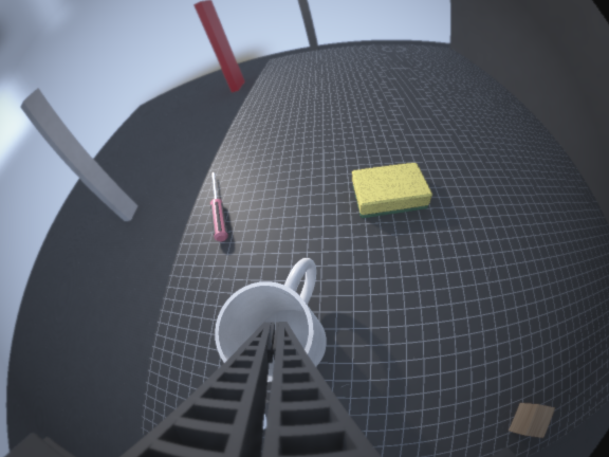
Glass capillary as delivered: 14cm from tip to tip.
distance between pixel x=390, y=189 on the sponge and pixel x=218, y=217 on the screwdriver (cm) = 22
